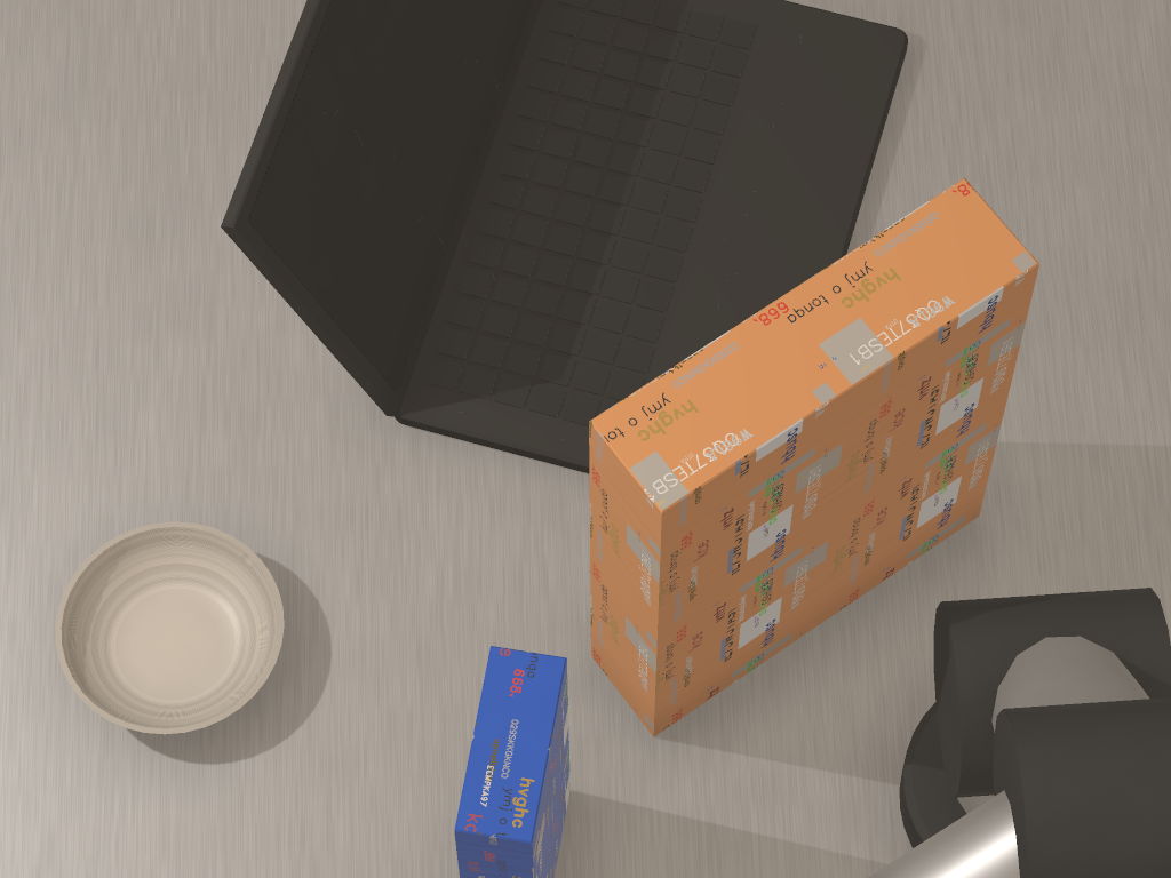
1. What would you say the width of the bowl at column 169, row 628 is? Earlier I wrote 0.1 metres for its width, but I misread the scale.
approx. 0.12 metres
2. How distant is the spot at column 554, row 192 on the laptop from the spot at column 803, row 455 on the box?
approx. 0.37 metres
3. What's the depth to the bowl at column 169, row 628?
approx. 1.83 metres
